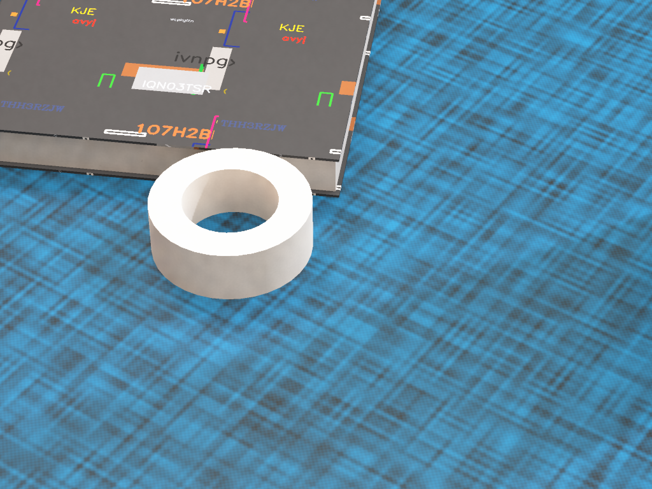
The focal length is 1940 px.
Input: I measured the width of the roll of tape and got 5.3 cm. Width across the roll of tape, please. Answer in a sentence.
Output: The span of the roll of tape from edge to edge is 5.3 cm.
